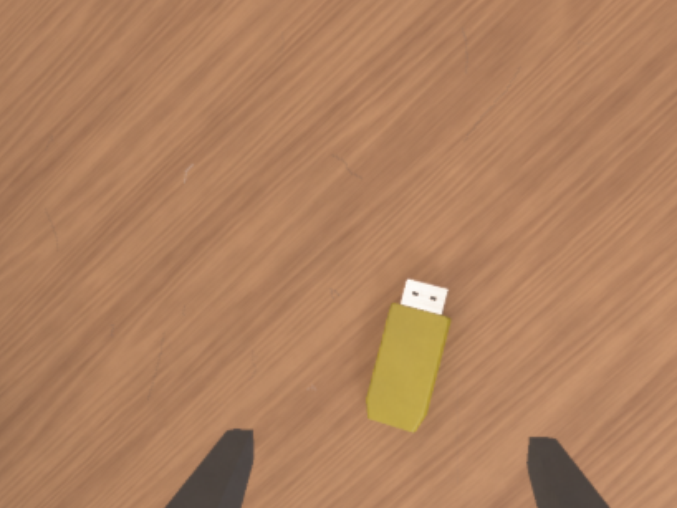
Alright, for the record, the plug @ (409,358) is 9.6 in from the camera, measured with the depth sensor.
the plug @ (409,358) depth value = 9.6 in
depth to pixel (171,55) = 11.5 in
